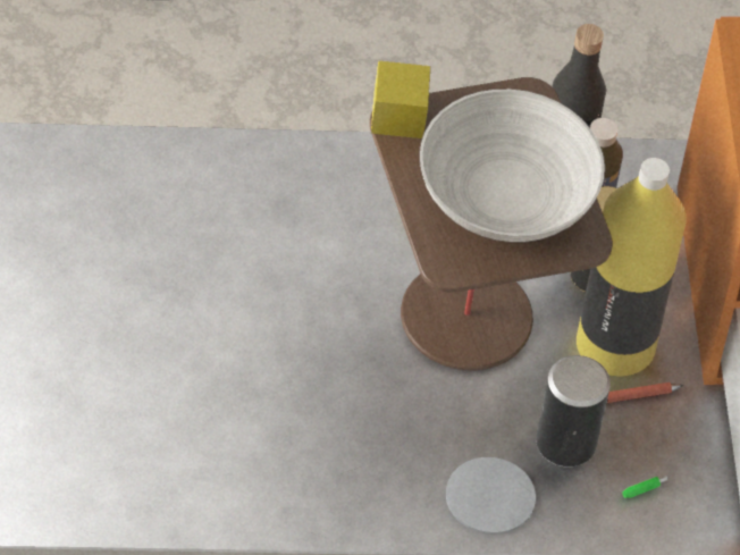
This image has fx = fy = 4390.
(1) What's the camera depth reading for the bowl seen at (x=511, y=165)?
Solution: 15.2 feet
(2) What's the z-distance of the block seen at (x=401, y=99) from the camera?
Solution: 15.1 feet
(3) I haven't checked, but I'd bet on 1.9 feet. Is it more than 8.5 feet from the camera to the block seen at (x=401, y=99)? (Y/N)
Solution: Y
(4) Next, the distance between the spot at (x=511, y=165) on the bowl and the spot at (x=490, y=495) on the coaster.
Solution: 1.2 feet
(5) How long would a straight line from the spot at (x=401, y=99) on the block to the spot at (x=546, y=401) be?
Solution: 1.2 feet
